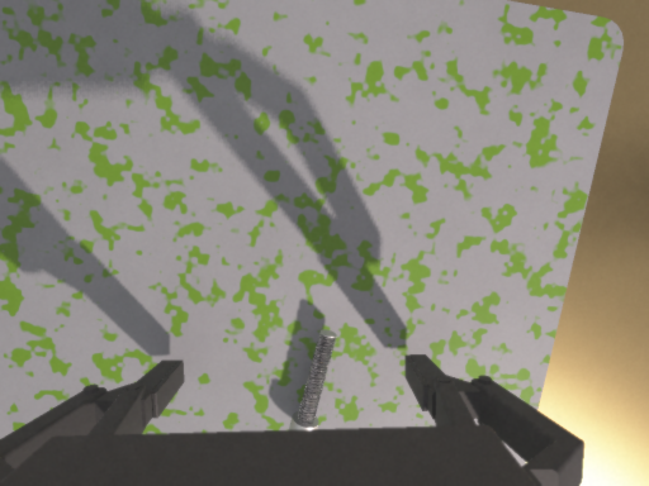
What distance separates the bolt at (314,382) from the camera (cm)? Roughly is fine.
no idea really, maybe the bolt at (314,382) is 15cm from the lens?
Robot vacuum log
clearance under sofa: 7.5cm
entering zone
17cm

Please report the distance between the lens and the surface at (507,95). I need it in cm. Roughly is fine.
16cm

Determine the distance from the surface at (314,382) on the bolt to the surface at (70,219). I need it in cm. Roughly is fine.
13cm

